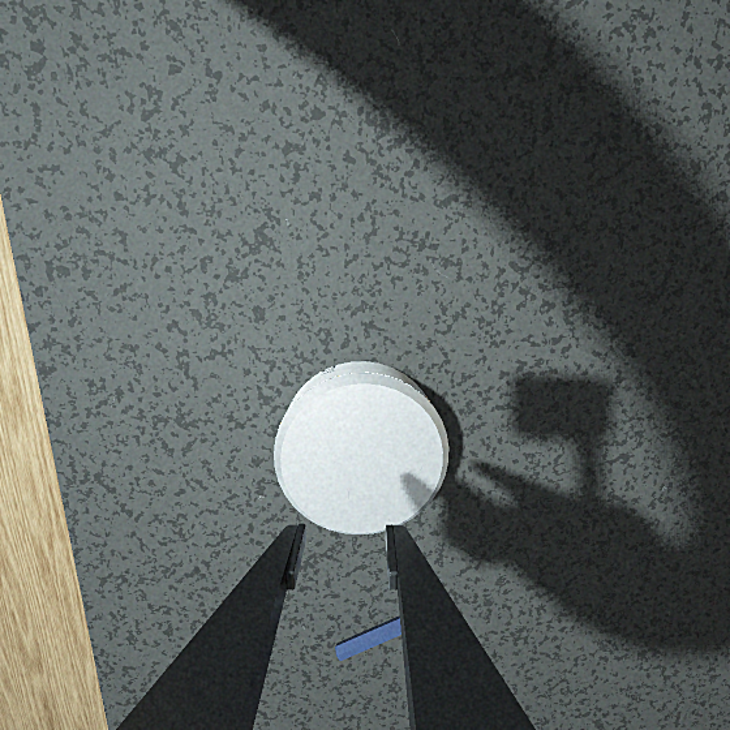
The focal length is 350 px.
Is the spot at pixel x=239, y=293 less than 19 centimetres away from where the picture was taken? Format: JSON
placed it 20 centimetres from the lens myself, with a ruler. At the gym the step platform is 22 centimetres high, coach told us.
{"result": false}
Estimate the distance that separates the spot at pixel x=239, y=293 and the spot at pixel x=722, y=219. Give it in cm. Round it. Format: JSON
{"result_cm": 29}
